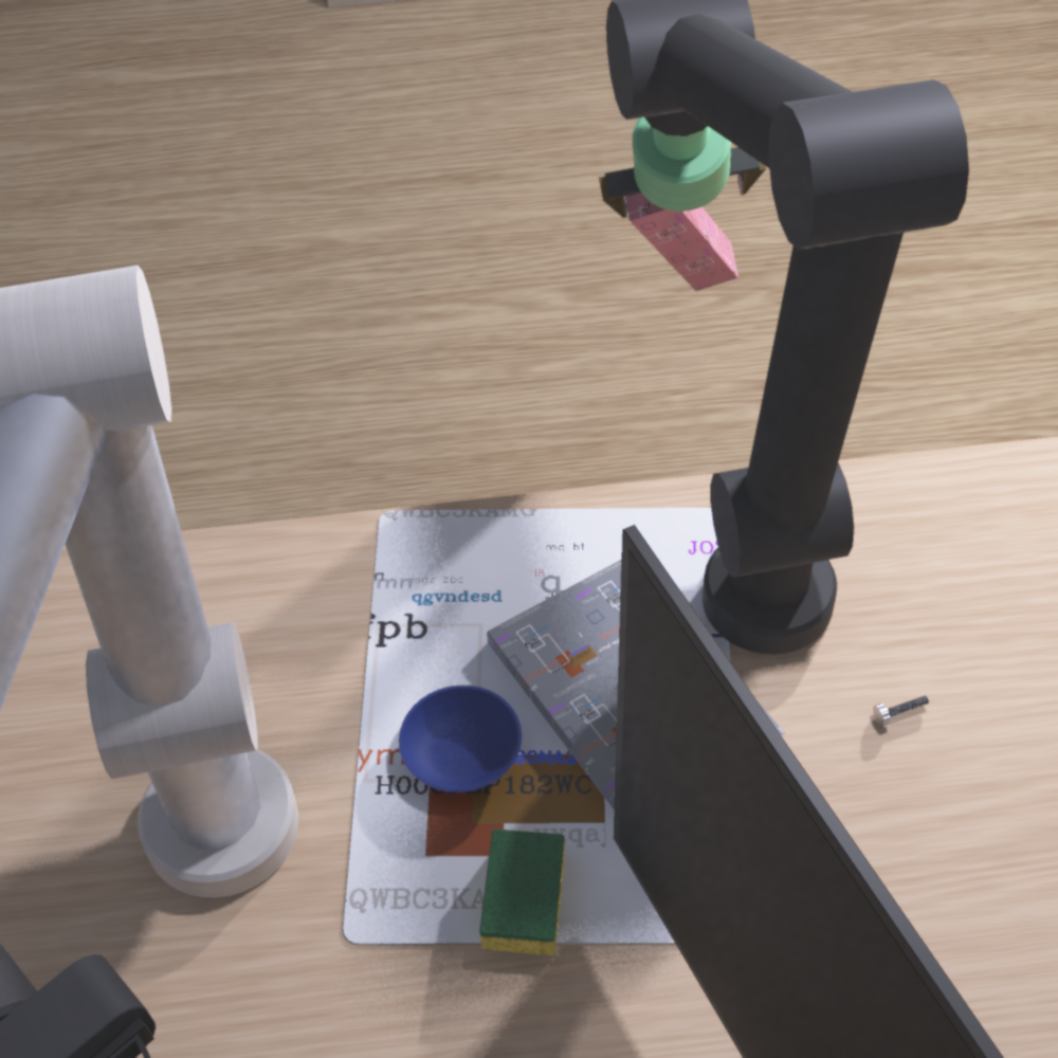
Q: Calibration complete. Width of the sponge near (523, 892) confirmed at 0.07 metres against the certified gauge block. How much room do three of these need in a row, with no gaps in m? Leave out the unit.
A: 0.21
